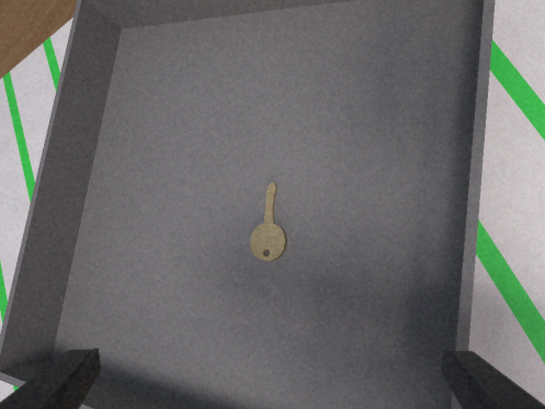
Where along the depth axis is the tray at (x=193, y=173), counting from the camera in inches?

10 in

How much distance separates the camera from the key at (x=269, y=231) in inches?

8.8 in

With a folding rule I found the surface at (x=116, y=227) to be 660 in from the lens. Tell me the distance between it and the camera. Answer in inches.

Roughly 10.6 in. The 660 in figure must have the wrong number or unit.

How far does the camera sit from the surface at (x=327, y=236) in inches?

8.5 in

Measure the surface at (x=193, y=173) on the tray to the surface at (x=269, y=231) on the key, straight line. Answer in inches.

2.5 in

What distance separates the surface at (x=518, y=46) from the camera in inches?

7.8 in

